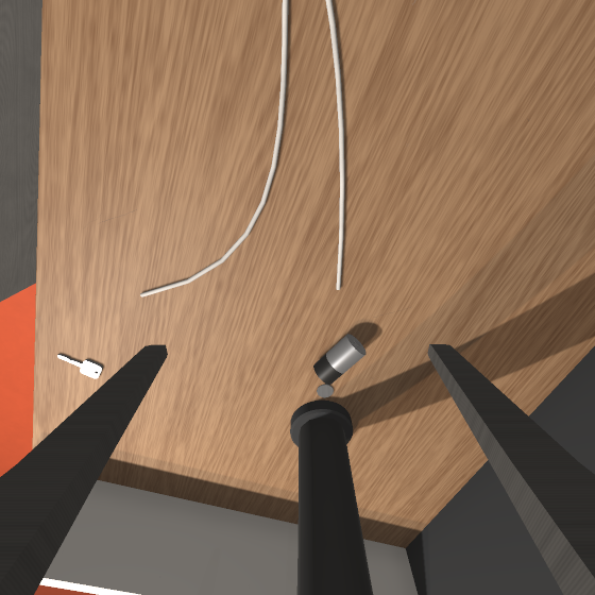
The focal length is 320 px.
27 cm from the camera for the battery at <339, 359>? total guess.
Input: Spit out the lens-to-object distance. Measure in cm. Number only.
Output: 38
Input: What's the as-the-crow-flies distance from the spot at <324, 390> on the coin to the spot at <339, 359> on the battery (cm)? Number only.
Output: 8
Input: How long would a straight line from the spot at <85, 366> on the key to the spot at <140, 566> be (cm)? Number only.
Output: 30
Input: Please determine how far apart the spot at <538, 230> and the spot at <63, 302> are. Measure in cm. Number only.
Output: 55
